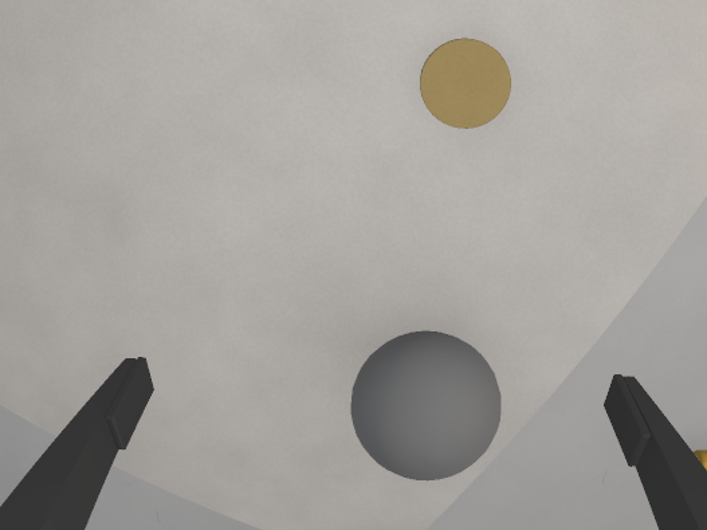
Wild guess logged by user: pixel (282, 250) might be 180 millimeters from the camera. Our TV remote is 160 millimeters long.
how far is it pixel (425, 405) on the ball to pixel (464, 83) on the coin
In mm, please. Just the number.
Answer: 72
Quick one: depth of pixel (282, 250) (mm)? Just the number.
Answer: 141
